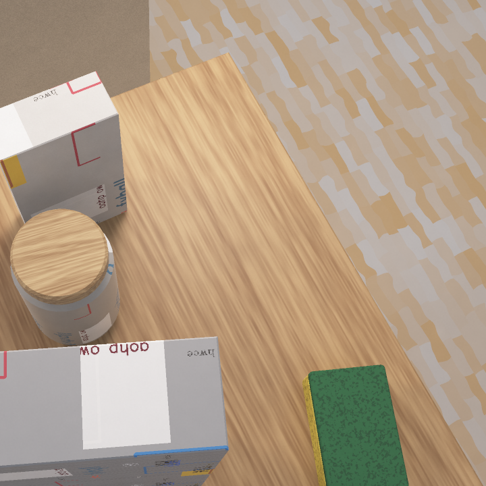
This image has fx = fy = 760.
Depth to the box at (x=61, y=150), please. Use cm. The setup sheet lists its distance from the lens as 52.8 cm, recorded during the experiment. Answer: 52.8
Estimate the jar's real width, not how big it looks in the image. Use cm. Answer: 7.1
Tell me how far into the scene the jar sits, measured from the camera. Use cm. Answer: 51.9
